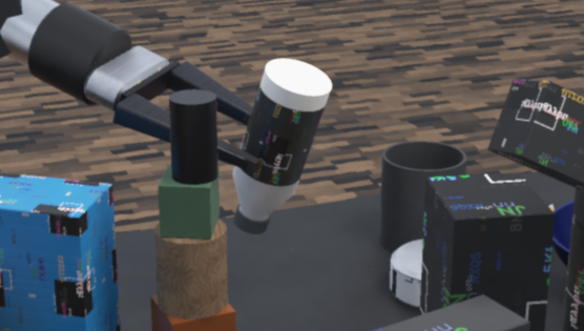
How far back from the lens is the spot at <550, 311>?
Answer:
108.1 centimeters
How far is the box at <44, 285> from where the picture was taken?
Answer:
91 centimeters
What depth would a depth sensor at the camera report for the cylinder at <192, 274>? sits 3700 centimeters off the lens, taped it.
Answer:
It looks closer to 90.5 centimeters, so I'd double-check that 3700 centimeters.
